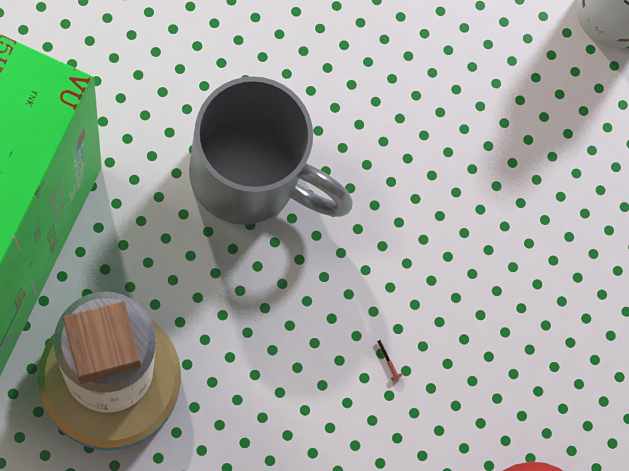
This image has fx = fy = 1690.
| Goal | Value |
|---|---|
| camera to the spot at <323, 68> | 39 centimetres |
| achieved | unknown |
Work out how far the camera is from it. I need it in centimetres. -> 109.4 cm
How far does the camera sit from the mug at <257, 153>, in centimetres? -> 107.5 cm
